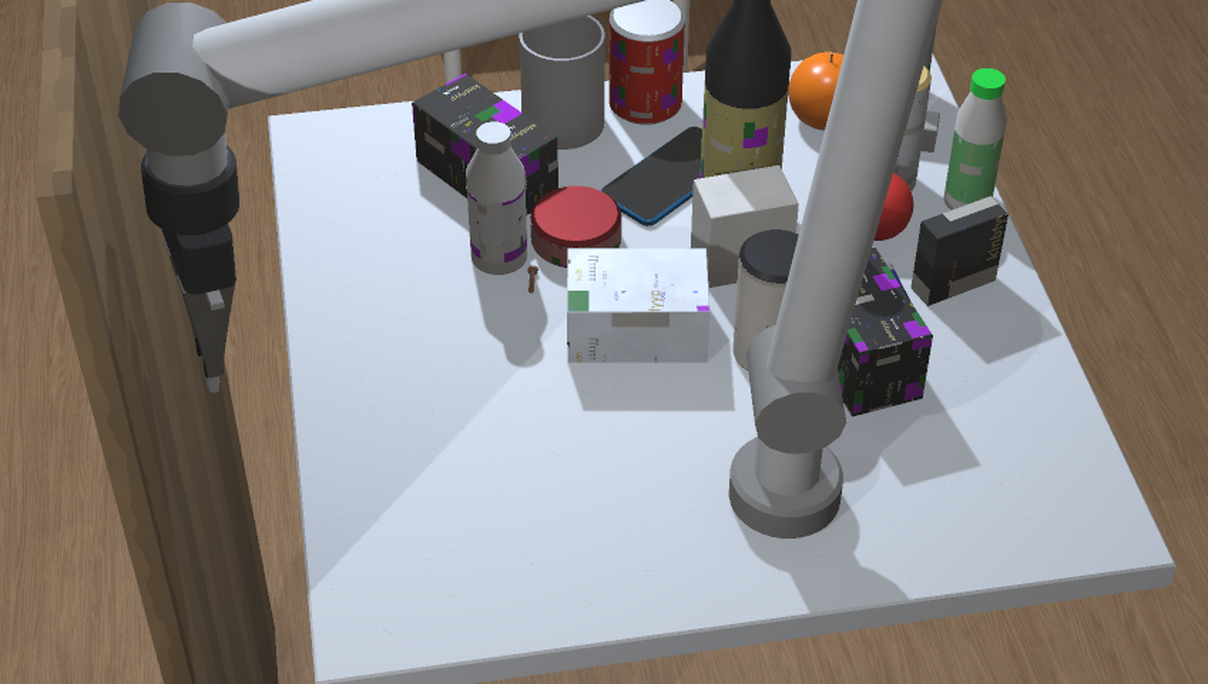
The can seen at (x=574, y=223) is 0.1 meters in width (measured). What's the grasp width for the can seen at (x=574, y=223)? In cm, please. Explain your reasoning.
Real size = 10.0 cm (given)
No estimate is needed, so the answer is 10.0 cm.
